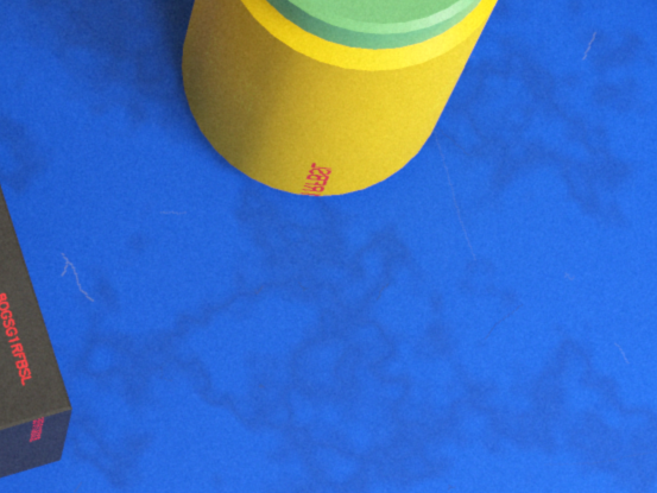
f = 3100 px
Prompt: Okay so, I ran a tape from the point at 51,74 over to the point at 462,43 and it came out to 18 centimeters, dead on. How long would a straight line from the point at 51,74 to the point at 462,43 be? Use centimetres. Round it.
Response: 18 centimeters.

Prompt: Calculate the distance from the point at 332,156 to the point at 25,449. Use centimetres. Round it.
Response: 14 centimeters.

